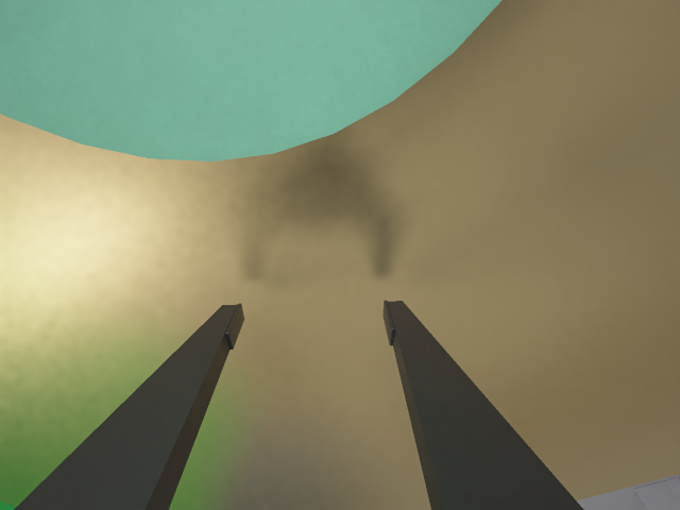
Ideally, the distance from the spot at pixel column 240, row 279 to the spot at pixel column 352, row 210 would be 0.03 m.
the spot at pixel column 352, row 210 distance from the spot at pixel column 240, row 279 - 0.06 m
